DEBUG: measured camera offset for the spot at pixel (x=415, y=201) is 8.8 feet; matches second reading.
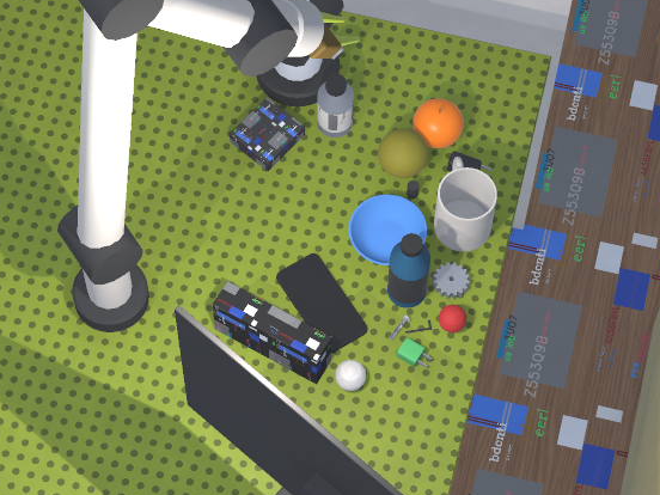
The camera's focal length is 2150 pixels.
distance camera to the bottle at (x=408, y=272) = 8.3 feet
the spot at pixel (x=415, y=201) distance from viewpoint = 8.8 feet
